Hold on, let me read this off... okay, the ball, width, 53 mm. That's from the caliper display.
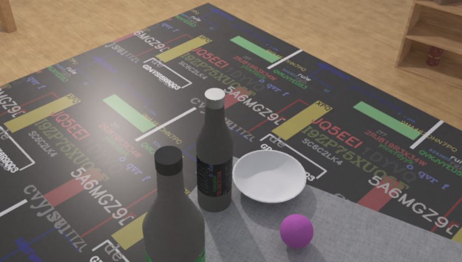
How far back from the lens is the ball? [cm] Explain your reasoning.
Real size ≈ 5.3 cm, as given
Edges: (279, 231), (313, 231)
Apparent size = 313 - 279 = 34 px
Focal length ≈ 500 px
Distance = focal length * real size / apparent size = 500 * 5.3 / 34 = 77.9 cm
